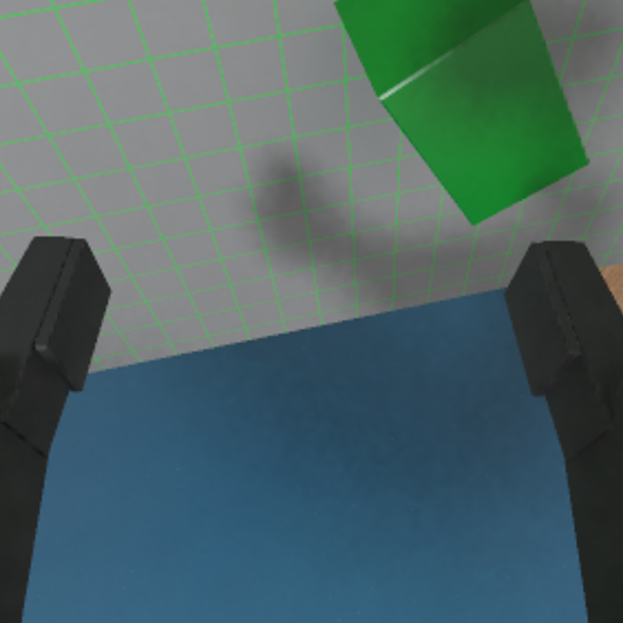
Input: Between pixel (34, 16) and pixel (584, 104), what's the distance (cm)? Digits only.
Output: 20.4
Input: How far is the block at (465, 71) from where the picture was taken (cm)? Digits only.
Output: 12
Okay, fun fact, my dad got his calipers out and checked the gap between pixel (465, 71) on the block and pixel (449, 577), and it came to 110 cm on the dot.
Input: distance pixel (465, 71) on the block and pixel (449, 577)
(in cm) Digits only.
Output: 110
